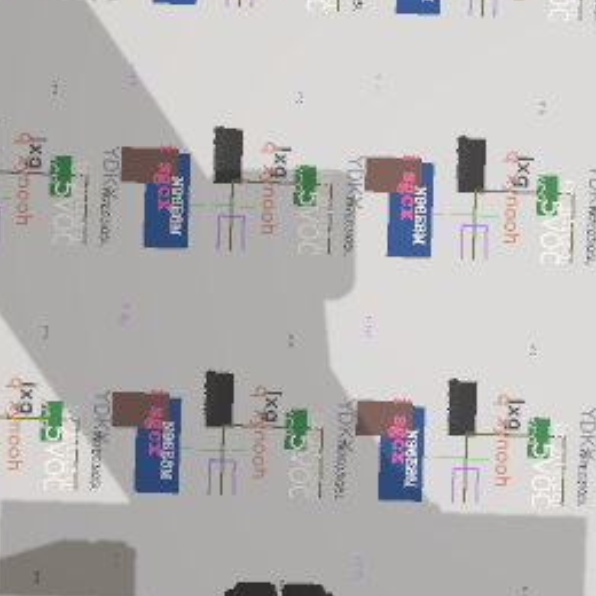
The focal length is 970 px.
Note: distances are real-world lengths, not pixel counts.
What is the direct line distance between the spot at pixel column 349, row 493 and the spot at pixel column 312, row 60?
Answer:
About 10.4 cm apart.
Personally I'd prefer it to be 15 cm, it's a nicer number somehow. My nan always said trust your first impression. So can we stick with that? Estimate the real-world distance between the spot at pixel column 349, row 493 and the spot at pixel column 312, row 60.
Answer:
Roughly 10.4 cm in a straight line.
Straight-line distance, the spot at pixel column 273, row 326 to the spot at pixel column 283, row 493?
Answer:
Estimated: 4 cm.
